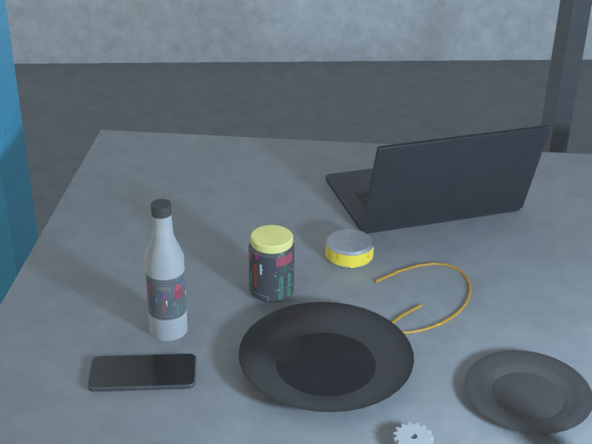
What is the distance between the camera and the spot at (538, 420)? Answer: 1.41m
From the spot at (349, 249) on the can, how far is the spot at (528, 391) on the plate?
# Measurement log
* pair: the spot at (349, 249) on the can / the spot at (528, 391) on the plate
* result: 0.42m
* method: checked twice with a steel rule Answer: 0.42m
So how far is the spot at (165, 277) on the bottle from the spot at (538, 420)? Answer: 0.58m
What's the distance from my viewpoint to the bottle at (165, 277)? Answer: 1.51m
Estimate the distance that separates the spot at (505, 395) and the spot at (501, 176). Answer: 0.51m
